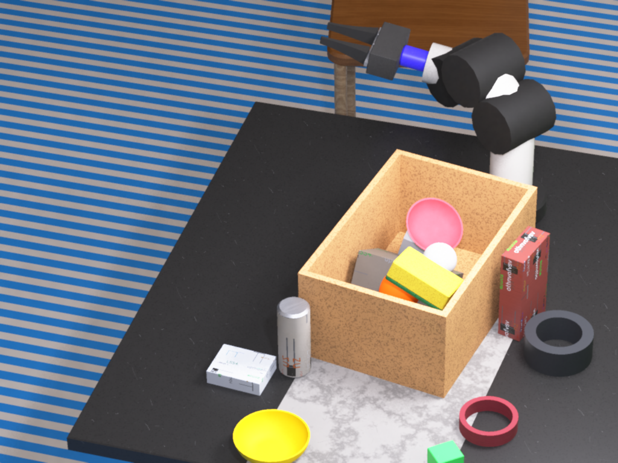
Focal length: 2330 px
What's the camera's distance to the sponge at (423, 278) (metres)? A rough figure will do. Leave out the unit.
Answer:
3.7
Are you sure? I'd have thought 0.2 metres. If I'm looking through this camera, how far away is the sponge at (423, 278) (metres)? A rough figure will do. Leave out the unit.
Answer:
3.7
